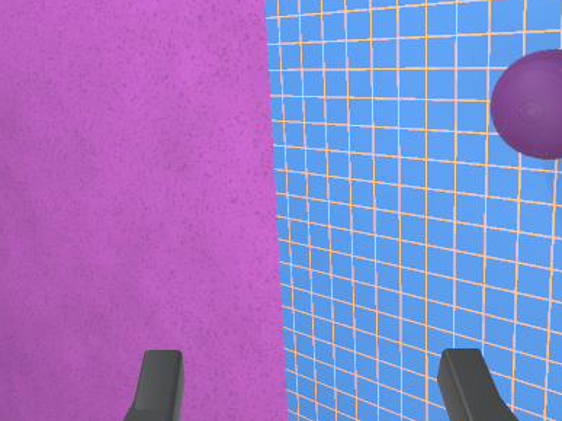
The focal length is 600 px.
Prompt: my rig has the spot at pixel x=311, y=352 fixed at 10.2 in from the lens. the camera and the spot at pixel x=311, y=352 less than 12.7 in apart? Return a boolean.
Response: True

